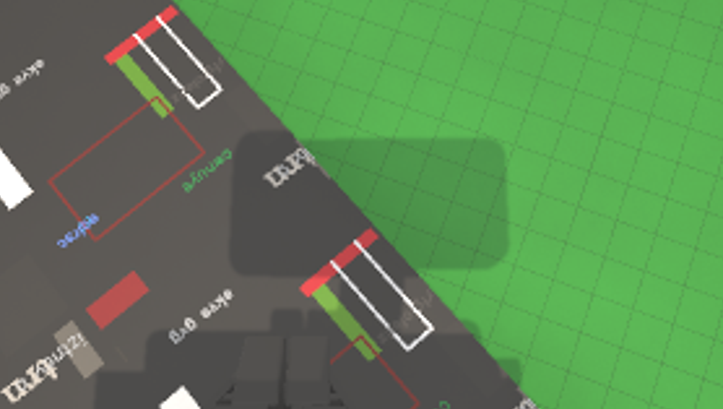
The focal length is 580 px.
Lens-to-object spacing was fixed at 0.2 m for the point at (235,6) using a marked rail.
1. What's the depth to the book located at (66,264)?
approximately 0.153 m
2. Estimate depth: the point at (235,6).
0.2 m
